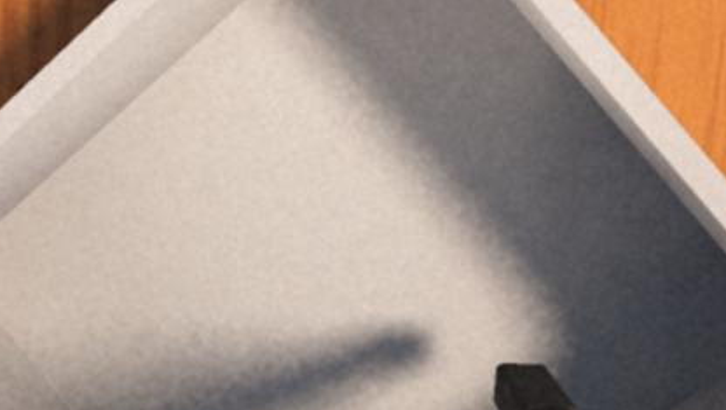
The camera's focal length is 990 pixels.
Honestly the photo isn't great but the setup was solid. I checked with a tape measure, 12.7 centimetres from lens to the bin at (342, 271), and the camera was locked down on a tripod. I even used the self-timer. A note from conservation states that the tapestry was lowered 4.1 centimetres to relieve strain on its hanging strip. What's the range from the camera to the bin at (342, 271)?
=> 12.7 centimetres
